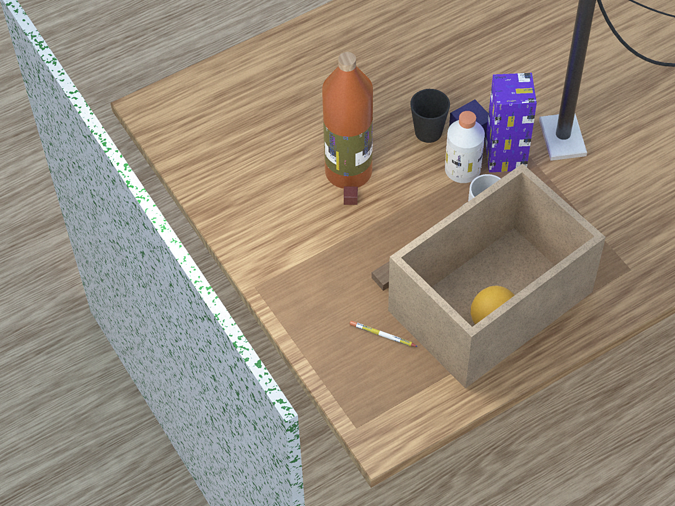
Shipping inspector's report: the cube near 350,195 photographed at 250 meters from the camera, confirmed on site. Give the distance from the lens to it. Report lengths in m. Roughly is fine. 250 meters can't be right. It looks like about 2.7 meters.
